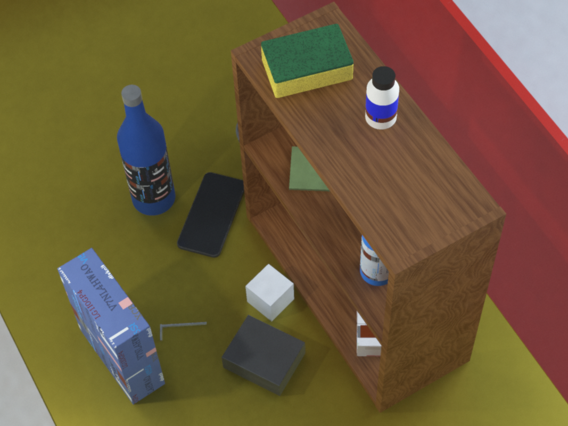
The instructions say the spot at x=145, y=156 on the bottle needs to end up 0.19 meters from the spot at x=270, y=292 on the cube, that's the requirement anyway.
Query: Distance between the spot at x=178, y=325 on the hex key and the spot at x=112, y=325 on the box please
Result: 0.24 meters
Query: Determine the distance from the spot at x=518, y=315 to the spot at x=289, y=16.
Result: 0.98 meters
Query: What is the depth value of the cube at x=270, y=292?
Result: 1.99 meters
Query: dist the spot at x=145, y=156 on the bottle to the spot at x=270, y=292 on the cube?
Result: 0.3 meters
